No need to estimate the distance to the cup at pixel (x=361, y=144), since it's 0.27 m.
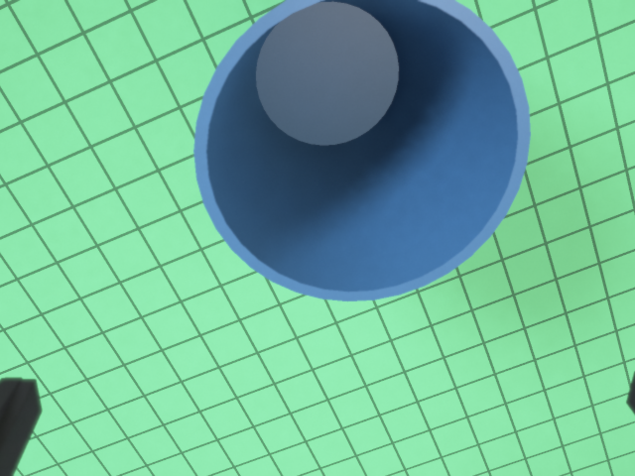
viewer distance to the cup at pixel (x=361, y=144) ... 0.27 m.
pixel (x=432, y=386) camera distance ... 0.339 m.
